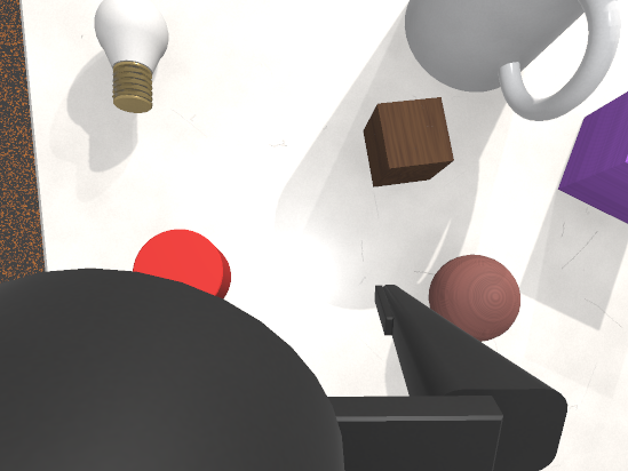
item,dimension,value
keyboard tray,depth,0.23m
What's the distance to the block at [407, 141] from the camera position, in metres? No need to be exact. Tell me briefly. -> Approximately 0.19m.
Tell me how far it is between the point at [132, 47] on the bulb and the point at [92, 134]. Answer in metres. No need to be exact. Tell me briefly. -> That's roughly 0.05m.
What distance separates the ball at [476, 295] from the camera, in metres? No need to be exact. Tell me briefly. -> It's about 0.17m away.
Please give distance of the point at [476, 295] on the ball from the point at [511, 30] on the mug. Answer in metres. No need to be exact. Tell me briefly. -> Roughly 0.11m in a straight line.
